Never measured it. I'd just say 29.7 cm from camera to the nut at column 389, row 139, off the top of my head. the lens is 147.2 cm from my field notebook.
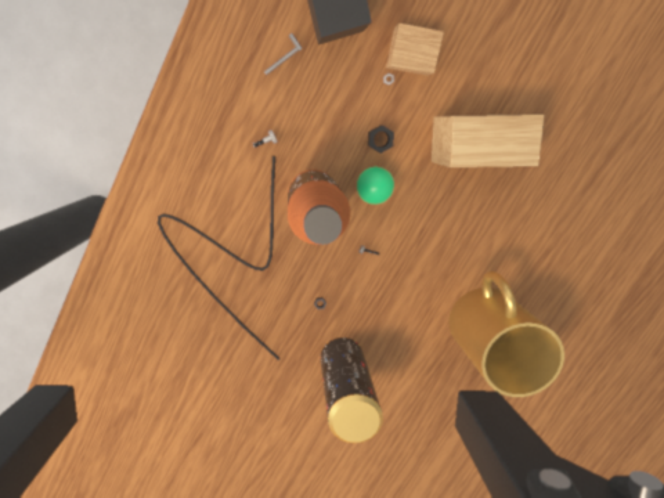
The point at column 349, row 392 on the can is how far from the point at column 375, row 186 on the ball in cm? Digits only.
20.8
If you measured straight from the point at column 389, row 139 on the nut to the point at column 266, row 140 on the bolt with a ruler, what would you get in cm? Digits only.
13.1
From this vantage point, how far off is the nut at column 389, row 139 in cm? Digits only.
51.8
